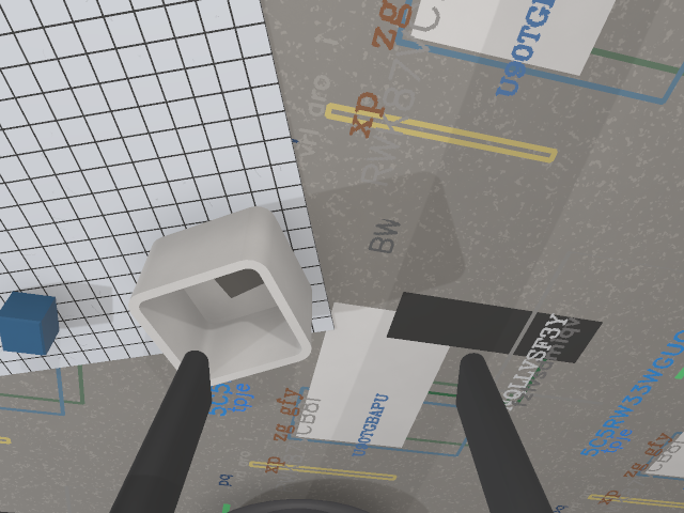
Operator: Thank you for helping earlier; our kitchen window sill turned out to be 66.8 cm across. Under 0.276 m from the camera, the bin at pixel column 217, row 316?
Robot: No
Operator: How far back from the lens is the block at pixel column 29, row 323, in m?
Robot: Roughly 0.394 m
